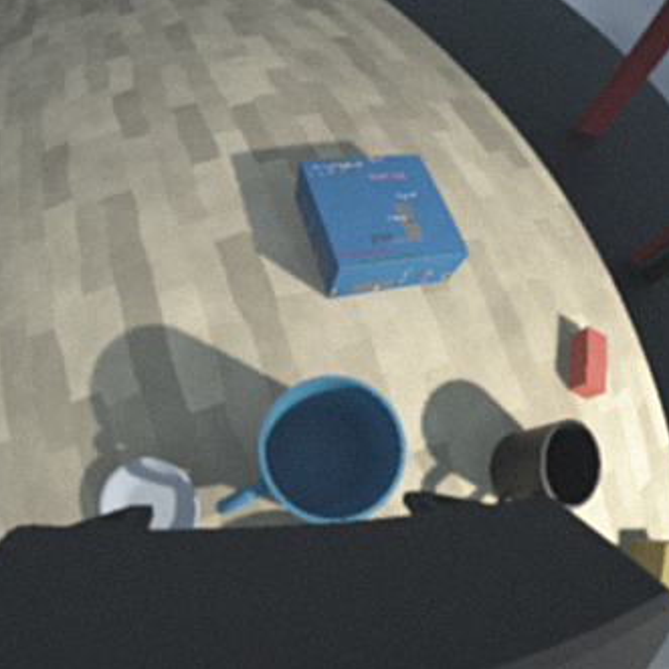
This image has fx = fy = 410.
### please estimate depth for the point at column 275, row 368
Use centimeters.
33

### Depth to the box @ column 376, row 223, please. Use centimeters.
33.5

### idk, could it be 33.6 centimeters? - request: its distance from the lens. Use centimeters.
33.5

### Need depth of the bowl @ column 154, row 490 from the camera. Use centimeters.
27.4

